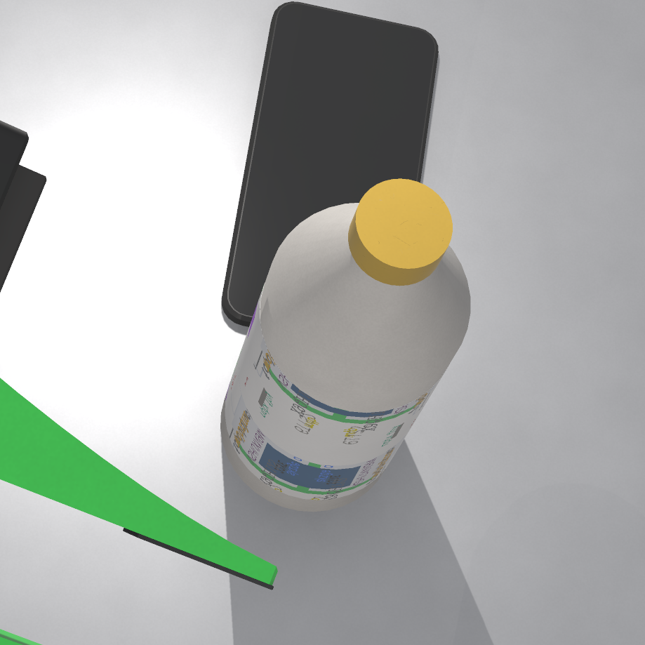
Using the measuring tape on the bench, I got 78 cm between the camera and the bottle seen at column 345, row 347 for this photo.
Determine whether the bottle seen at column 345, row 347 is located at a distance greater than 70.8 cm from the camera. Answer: yes
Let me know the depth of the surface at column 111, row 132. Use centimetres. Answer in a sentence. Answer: The depth of the surface at column 111, row 132 is 98.8 cm.
